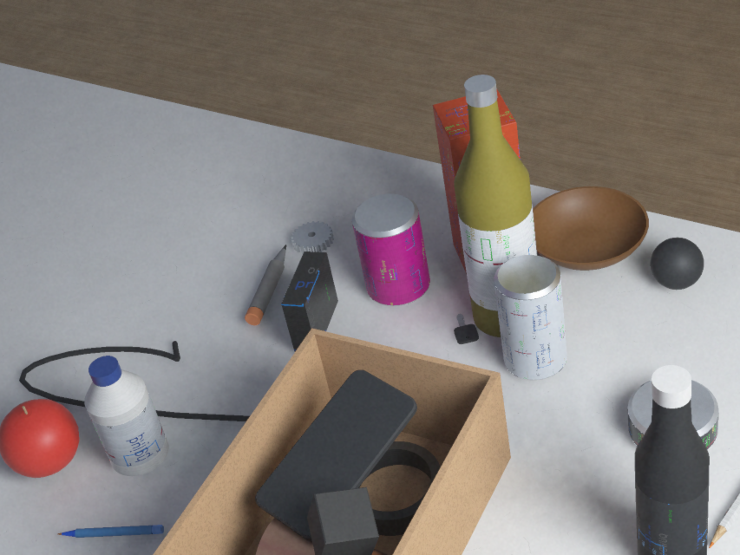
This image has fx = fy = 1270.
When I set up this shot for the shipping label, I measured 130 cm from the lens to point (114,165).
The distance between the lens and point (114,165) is 130 cm.
